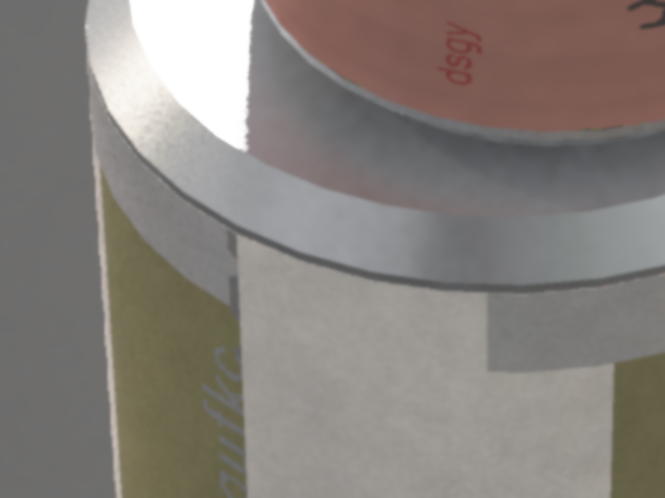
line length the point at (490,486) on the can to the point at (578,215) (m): 0.028
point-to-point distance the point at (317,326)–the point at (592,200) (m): 0.026
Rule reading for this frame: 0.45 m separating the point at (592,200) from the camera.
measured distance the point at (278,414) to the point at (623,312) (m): 0.036
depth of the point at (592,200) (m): 0.45
